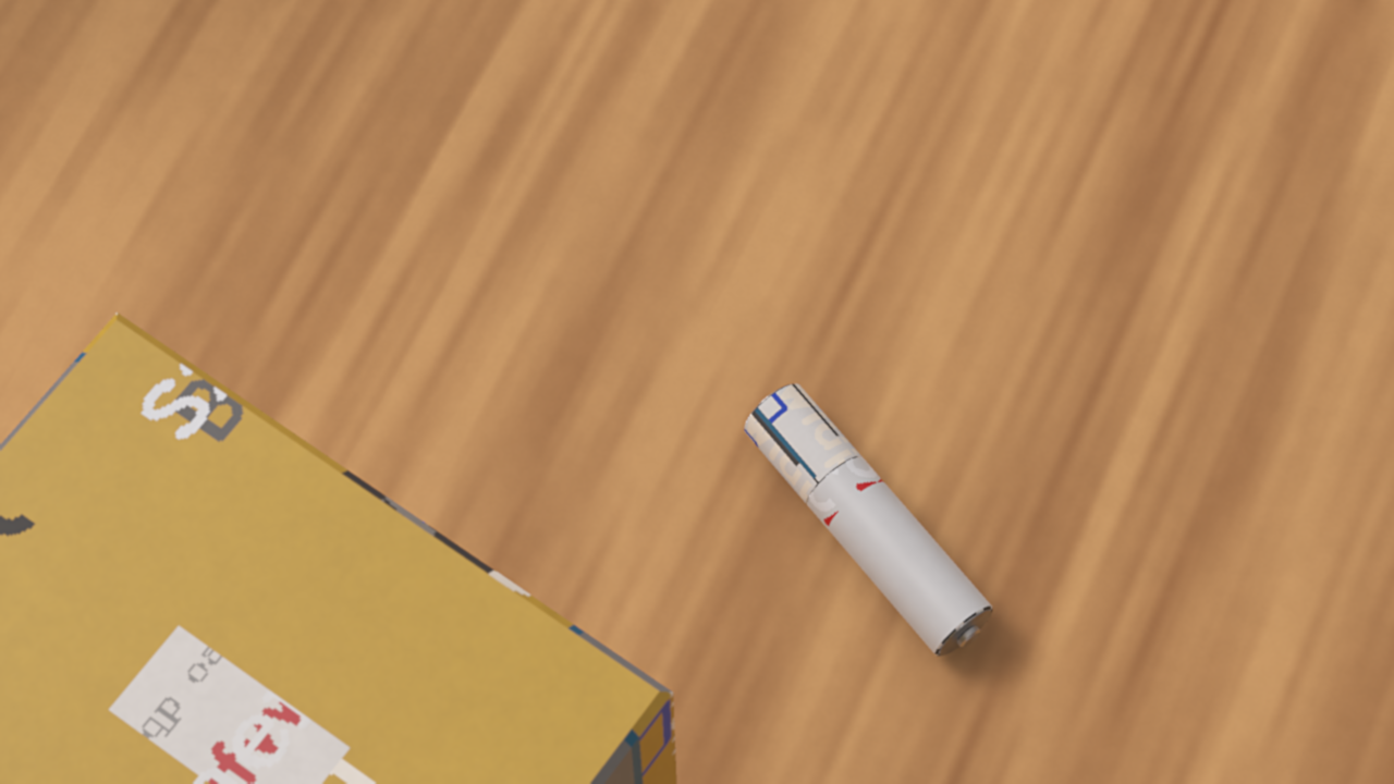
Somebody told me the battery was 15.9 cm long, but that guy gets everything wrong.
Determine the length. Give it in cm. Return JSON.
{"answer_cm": 4.6}
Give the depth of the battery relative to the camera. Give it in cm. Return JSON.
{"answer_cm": 41.1}
